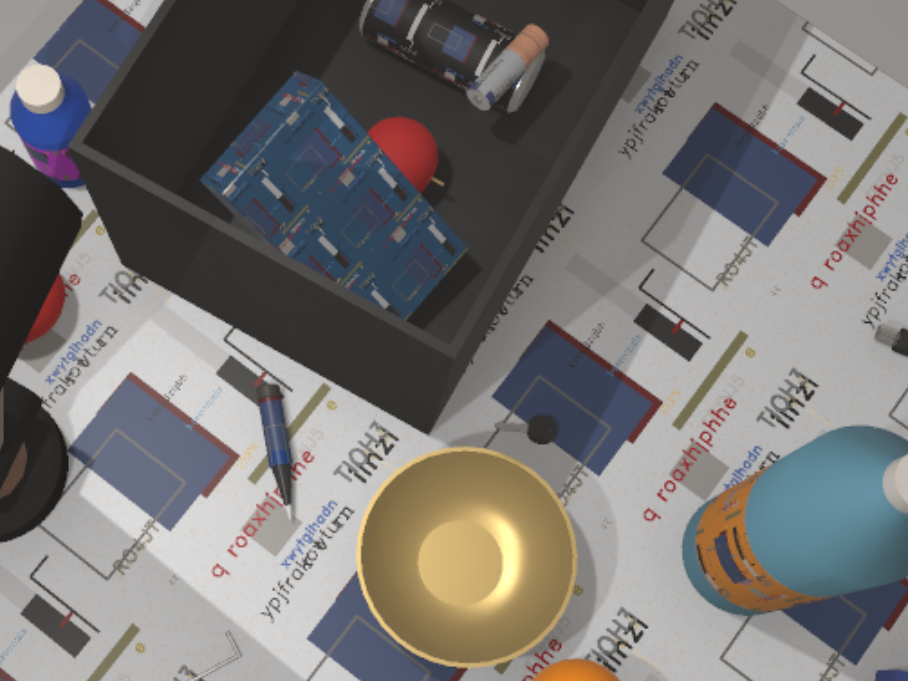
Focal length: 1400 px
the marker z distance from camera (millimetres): 989
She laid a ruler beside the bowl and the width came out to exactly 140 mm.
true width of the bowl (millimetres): 140
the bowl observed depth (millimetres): 929
